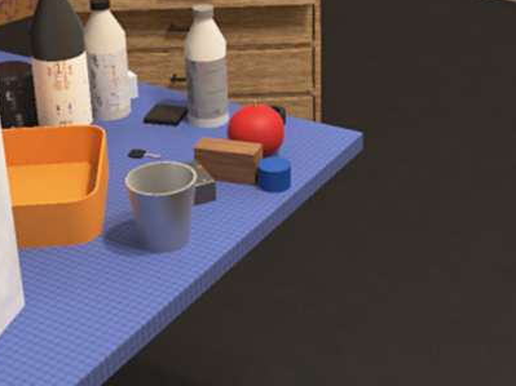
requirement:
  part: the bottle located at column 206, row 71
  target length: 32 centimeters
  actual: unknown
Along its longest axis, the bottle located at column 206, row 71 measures 19 centimeters.
